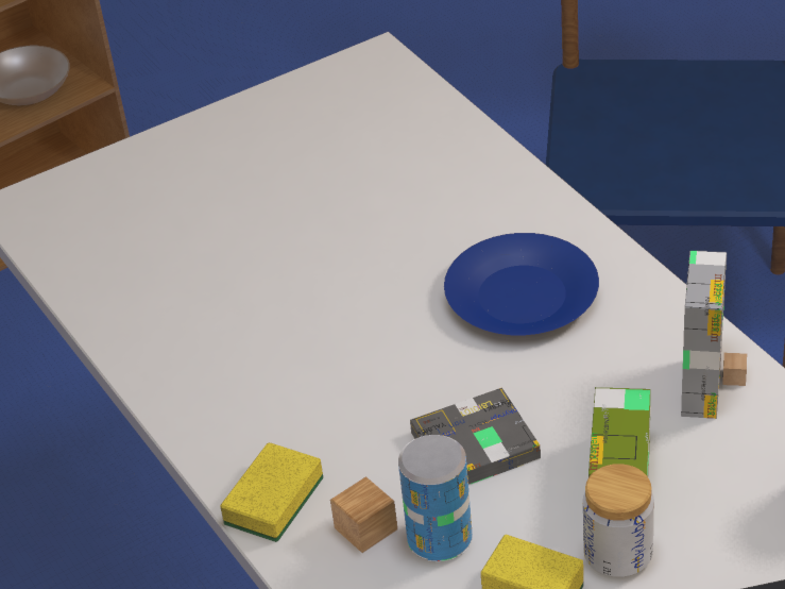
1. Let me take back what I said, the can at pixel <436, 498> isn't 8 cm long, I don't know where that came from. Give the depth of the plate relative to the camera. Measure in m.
Approx. 2.18 metres
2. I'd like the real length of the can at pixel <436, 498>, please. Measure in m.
Approx. 0.13 metres
